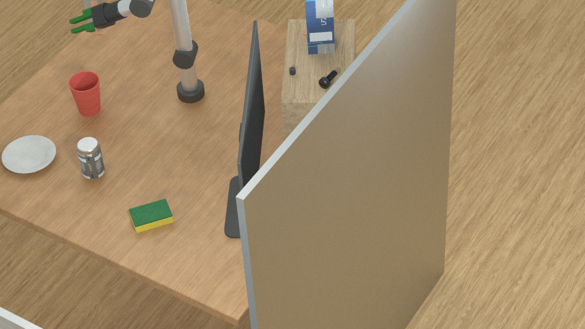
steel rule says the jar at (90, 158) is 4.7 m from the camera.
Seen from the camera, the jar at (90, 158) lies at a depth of 4.7 m.
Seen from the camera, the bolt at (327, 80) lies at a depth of 4.6 m.
